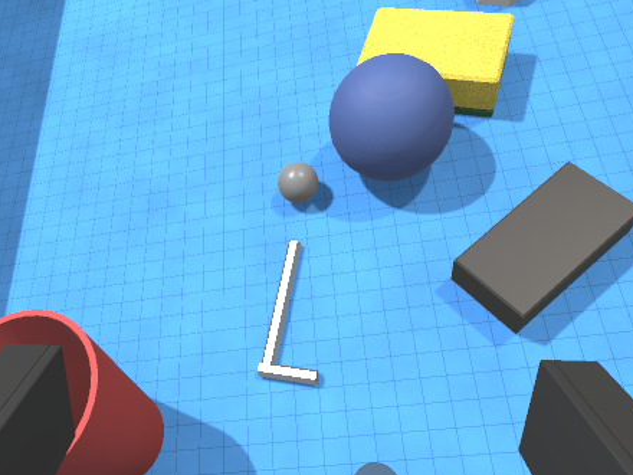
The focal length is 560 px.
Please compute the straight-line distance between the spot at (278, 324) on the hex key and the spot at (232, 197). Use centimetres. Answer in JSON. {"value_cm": 10.5}
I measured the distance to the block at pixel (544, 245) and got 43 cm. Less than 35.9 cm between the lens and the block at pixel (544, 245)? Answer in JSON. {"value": false}
